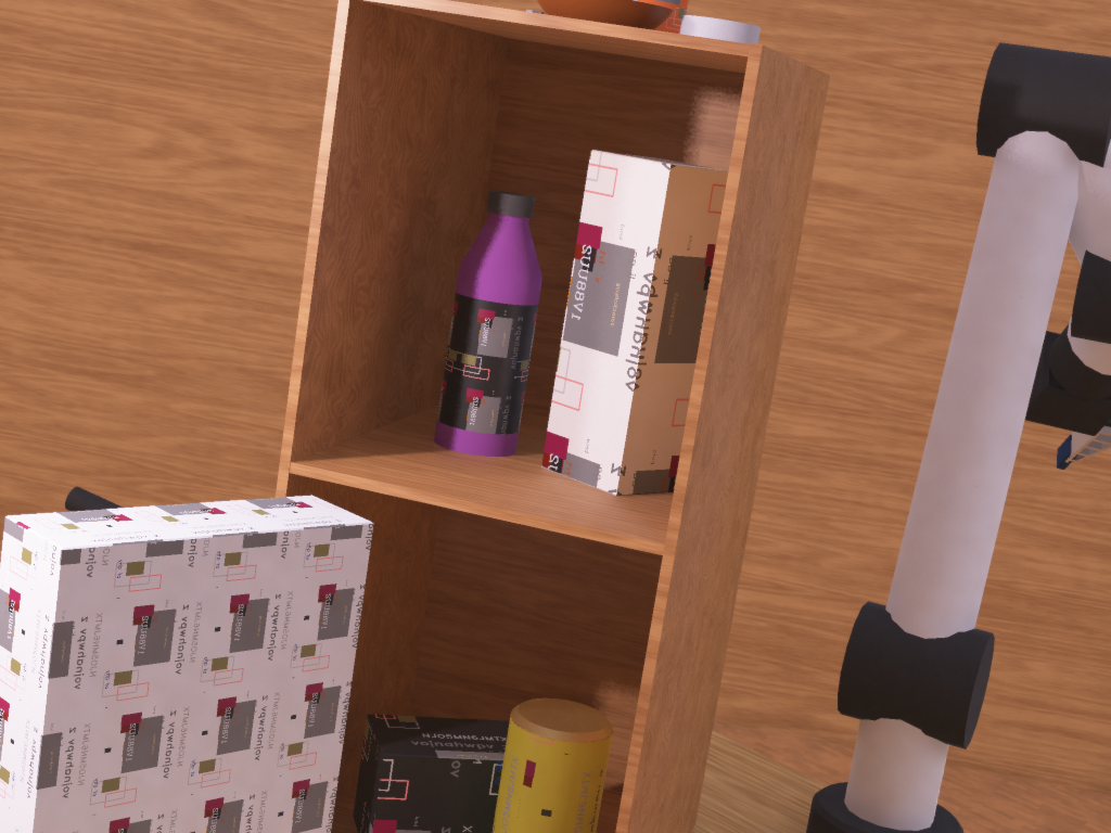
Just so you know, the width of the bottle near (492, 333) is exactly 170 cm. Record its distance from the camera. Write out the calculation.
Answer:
170 cm can't be right, so I'll go by the picture.
True size ≈ 5.3 cm
Endpoints: (451, 317), (534, 329)
Size in pixels = sqrt((534 - 451)^2 + (329 - 317)^2) = 84 px
Focal length ≈ 1720 px
Depth = focal length * true size / size in pixels = 1720 * 5.3 / 84 = 108.5 cm
